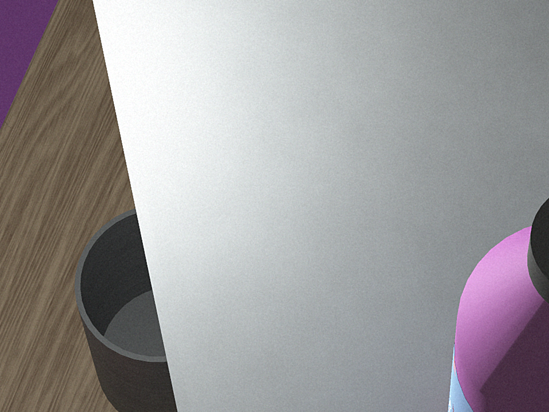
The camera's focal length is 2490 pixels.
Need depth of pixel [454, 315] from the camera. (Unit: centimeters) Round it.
78
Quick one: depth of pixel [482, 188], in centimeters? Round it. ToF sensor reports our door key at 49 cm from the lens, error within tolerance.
80
